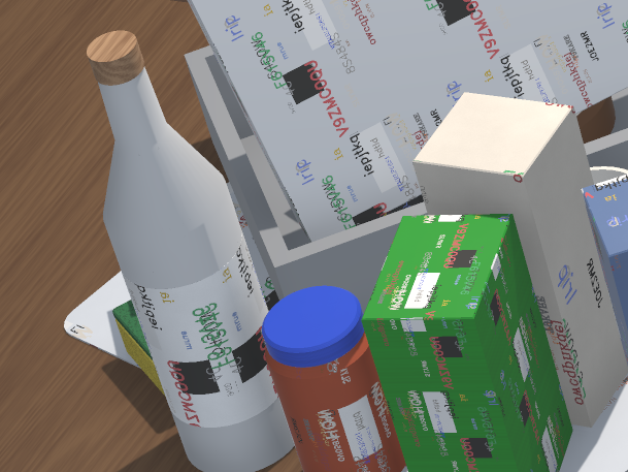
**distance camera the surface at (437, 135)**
2.43 m.

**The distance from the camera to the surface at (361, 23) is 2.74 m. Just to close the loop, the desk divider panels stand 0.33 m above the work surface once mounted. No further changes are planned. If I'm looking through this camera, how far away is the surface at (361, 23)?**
2.74 m.

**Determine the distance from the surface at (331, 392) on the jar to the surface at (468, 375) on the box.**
0.12 m.

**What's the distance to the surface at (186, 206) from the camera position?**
2.59 m.

